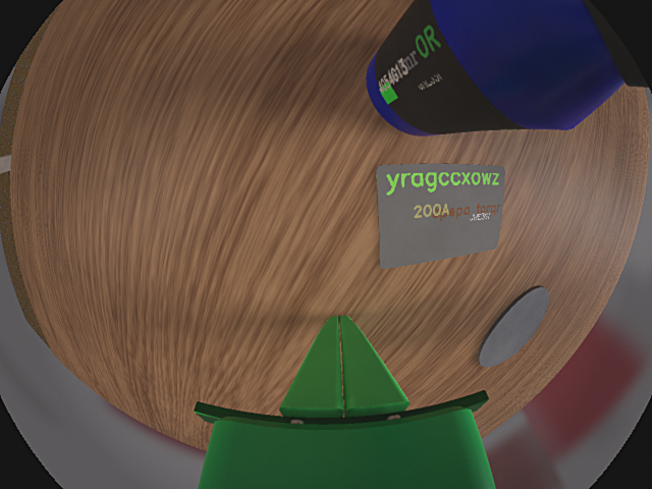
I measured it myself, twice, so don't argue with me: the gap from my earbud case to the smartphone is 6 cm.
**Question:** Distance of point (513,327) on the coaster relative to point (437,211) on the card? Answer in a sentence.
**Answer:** They're about 16 cm apart.

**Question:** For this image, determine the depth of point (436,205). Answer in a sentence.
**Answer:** It's 11 cm away.

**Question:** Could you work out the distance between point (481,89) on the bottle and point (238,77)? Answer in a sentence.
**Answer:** The distance is about 10 cm.

